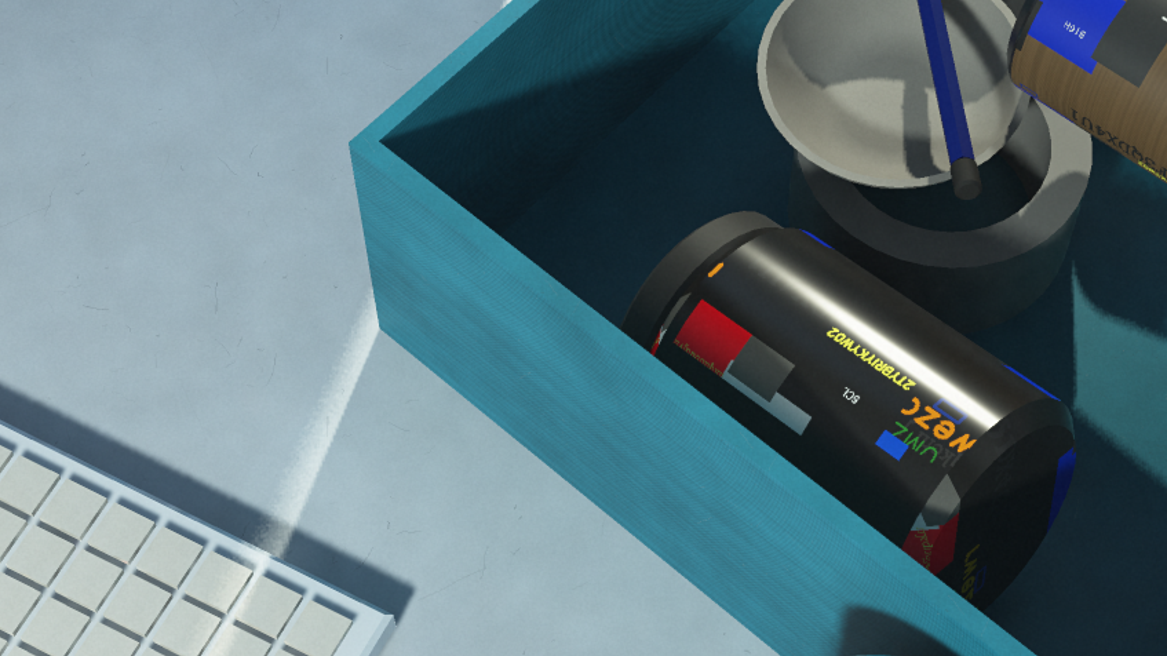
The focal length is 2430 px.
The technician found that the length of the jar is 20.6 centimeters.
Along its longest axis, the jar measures 20.6 centimeters.
